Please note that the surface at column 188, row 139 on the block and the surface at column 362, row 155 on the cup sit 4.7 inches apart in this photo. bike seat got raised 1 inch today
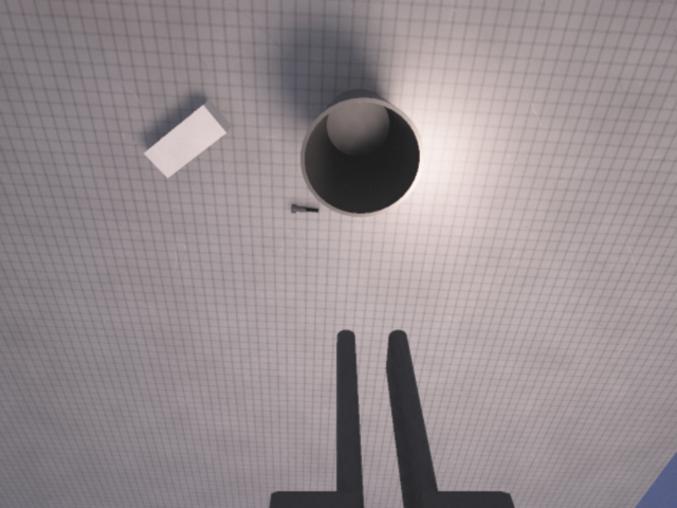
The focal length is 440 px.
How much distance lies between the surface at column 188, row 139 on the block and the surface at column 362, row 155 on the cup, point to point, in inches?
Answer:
4.7 inches
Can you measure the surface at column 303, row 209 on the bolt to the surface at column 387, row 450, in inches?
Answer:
Roughly 12.5 inches
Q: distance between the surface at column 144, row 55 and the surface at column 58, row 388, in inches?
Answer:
Roughly 13.9 inches
